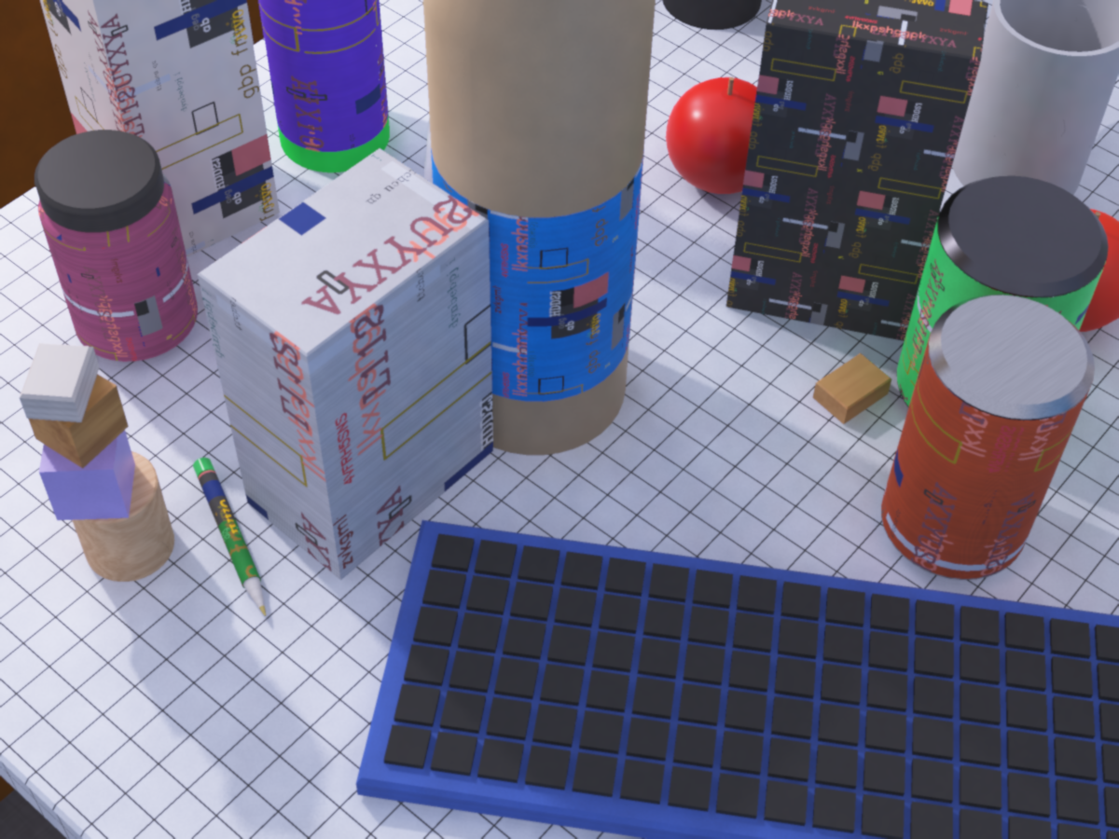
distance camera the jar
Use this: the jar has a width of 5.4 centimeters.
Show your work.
Real size ≈ 5.4 cm (your figure)
Endpoints: (54, 264), (179, 225)
Size in pixels = √((179 − 54)² + (264 − 225)²) = 131 px
Focal length ≈ 1660 px
Depth = focal length × real size ÷ size in pixels = 1660 × 5.4 ÷ 131 = 68.4 cm
